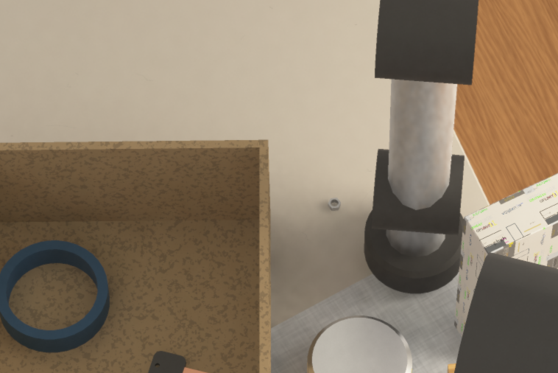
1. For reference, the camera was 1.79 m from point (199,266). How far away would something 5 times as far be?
That comes to 8.95 m.
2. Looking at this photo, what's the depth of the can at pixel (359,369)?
That's 1.72 m.
